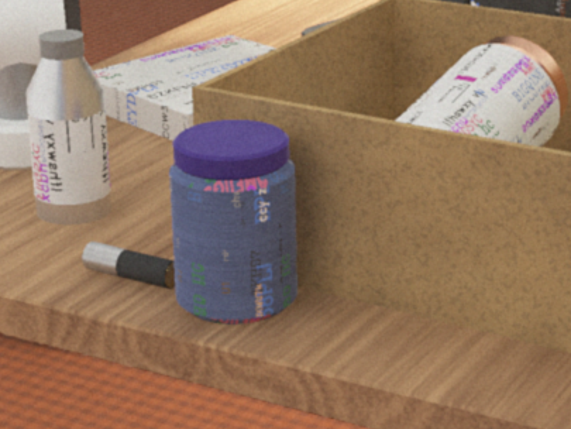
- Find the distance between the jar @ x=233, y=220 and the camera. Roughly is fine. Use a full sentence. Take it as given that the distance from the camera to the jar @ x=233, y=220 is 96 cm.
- The jar @ x=233, y=220 is at a depth of 96 cm.
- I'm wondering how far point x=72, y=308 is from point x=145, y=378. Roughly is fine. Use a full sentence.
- The segment joining point x=145, y=378 and point x=72, y=308 has a length of 146 cm.
